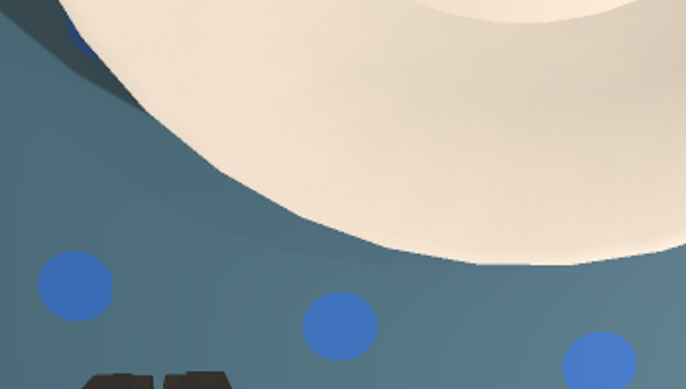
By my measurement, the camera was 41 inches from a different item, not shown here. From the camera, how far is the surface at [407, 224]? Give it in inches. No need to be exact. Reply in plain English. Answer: Measured from the camera, the surface at [407, 224] is 9 inches away.
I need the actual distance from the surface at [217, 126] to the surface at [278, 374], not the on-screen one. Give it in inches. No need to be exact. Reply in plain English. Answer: Taking depth into account, the surface at [217, 126] and the surface at [278, 374] are 3 inches apart.
